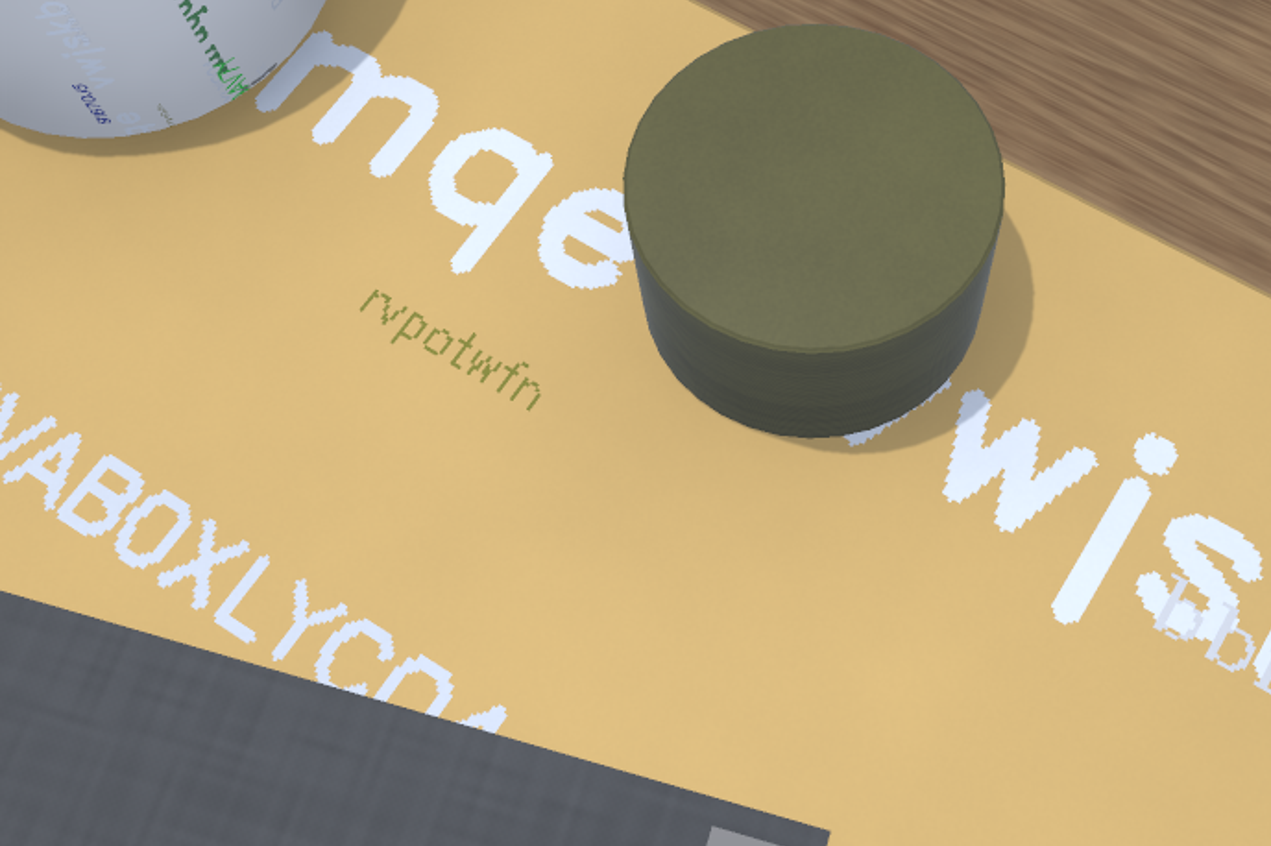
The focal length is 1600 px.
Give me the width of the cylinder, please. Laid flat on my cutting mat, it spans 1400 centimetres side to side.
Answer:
Roughly 5.5 centimetres. The 1400 centimetres figure must have the wrong number or unit.
